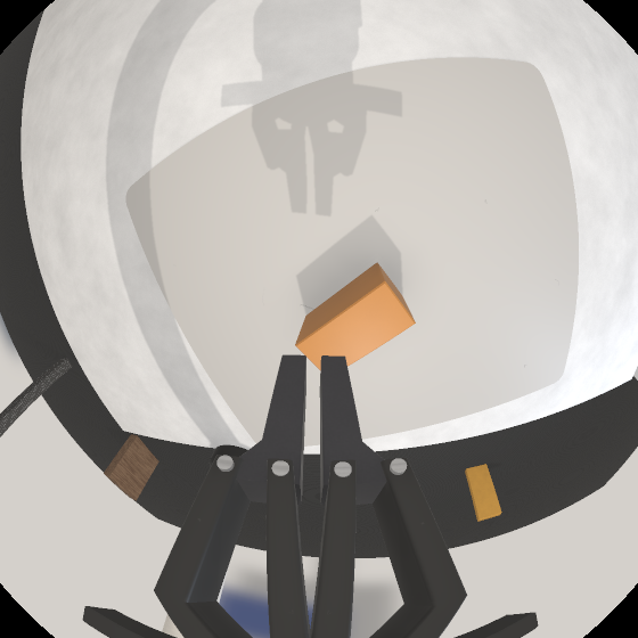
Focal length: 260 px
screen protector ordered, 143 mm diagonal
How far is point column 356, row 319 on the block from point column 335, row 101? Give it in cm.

14.7 cm.

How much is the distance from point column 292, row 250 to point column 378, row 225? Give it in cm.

6.4 cm.

